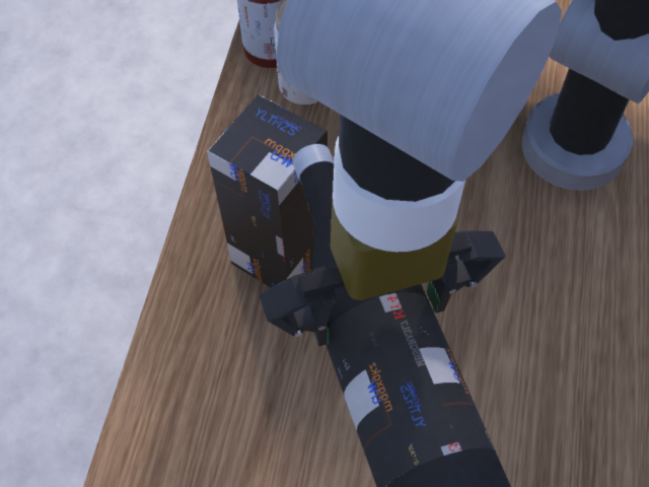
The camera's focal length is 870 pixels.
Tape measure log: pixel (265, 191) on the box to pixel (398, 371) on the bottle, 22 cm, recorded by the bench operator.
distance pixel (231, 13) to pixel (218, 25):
5 cm
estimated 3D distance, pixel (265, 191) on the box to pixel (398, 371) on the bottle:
22 cm
